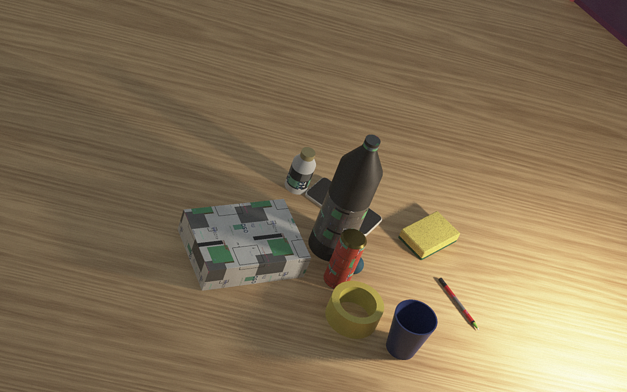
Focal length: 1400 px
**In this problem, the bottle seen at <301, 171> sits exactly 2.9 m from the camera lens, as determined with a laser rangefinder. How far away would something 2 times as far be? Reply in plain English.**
That would be 5.8 m.

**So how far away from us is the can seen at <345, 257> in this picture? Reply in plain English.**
Depth: 2.7 m.

